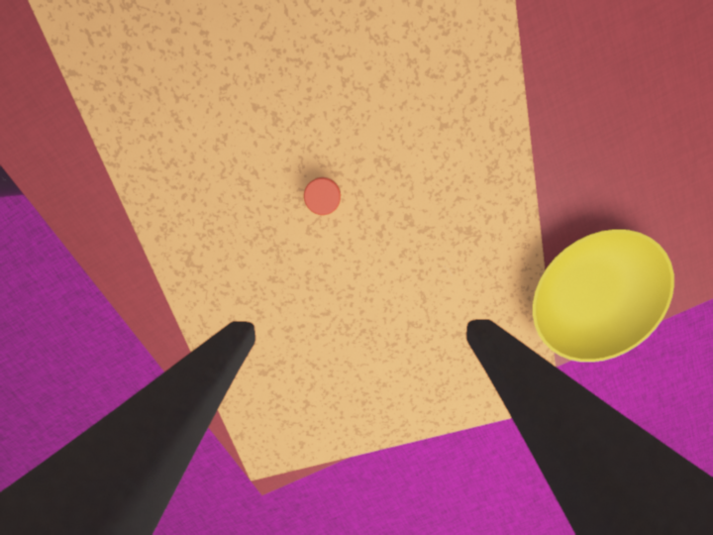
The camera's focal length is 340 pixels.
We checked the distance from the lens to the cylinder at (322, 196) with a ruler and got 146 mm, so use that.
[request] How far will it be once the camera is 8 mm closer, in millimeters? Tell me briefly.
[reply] That would be 138 mm.
